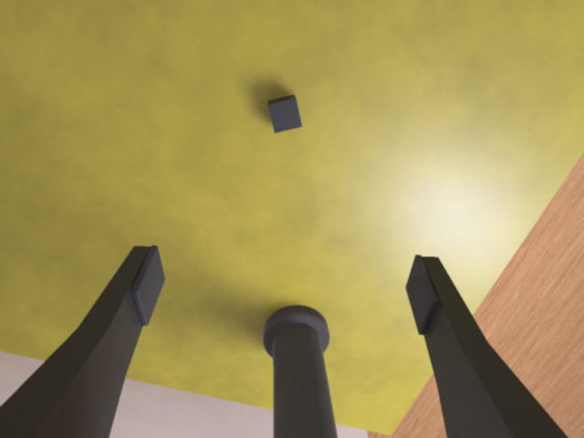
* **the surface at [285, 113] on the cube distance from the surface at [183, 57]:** 115 mm
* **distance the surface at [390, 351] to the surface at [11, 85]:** 562 mm
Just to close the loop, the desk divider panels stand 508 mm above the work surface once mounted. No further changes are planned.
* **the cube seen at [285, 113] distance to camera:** 392 mm
